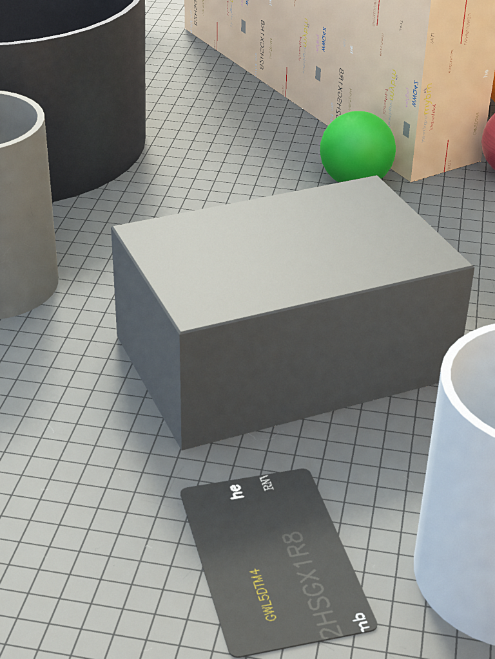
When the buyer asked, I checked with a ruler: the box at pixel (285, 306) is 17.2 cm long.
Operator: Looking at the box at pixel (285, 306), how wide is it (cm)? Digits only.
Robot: 11.2
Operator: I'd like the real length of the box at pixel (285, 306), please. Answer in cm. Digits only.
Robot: 17.2
